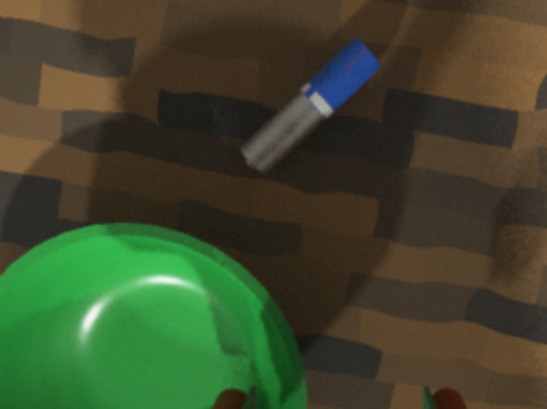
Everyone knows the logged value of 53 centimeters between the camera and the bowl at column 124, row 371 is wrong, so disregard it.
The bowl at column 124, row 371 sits 16 centimeters from the camera.
